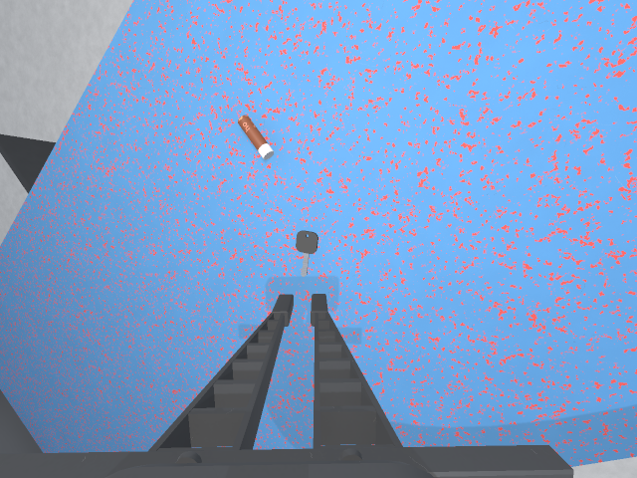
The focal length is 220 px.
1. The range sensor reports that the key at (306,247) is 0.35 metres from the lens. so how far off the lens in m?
0.35
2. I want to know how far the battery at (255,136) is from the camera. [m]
0.324
